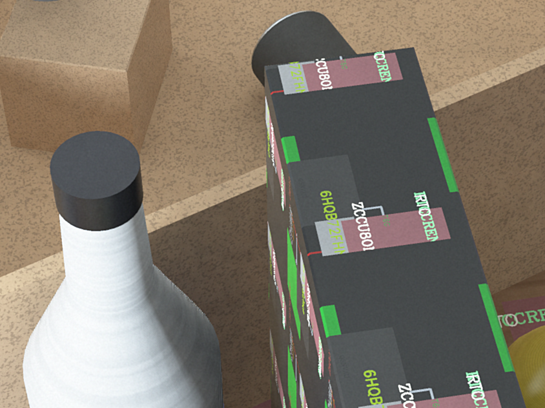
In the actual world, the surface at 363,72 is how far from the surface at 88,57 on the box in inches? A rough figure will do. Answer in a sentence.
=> In the real scene, the surface at 88,57 on the box and the surface at 363,72 are separated by 13 inches, point to point.
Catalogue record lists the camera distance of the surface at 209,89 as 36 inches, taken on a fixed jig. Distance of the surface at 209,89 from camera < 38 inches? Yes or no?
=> Yes
